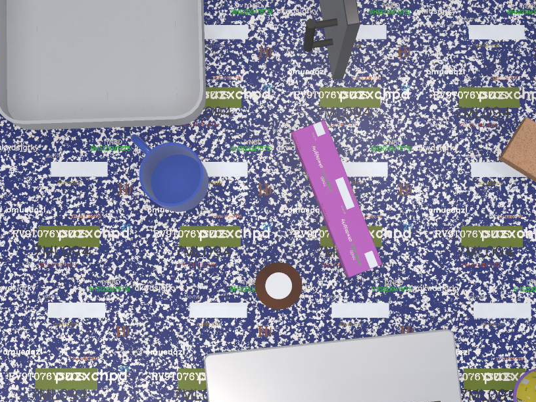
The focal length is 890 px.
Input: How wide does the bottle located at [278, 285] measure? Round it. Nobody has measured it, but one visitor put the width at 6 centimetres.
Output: ~5 centimetres
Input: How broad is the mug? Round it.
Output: ~8 centimetres
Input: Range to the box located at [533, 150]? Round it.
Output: ~112 centimetres
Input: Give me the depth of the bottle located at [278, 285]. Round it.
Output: ~100 centimetres
